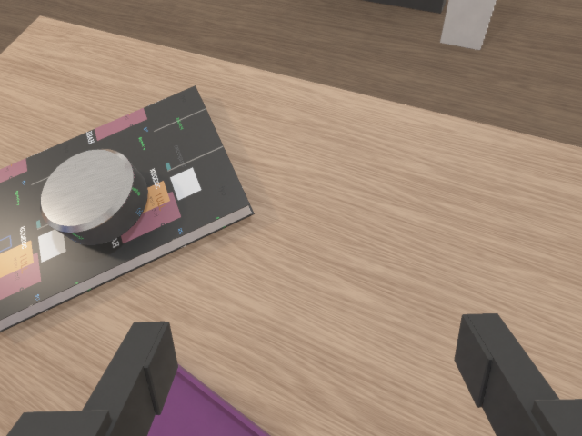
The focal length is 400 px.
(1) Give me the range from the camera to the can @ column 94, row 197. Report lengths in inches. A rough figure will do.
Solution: 13 inches.
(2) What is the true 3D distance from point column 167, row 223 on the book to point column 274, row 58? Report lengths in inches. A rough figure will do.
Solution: 57 inches.
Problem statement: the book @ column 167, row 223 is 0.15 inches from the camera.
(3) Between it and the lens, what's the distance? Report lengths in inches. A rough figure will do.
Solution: That 0.15 inches doesn't fit this picture. I'd estimate 14 inches.
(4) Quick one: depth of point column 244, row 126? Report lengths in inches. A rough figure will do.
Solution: 17 inches.
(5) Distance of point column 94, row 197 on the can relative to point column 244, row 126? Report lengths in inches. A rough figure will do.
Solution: 6 inches.
